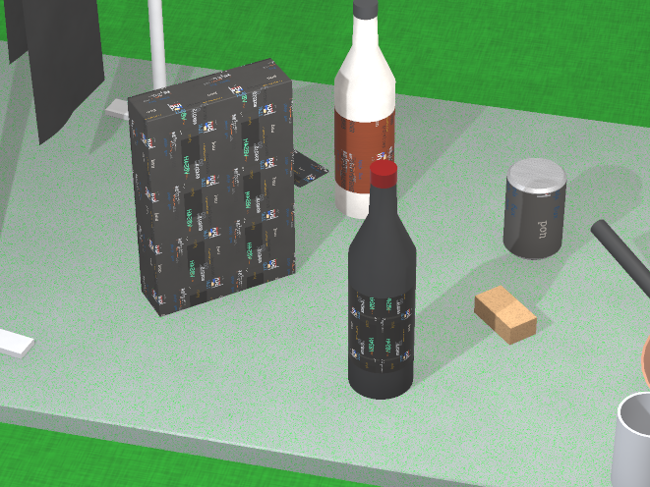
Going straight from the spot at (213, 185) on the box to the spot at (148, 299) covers 0.2 m.
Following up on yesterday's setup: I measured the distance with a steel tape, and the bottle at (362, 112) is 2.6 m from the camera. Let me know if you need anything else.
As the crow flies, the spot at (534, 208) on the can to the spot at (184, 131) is 0.5 m.
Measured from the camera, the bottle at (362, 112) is 2.6 m away.
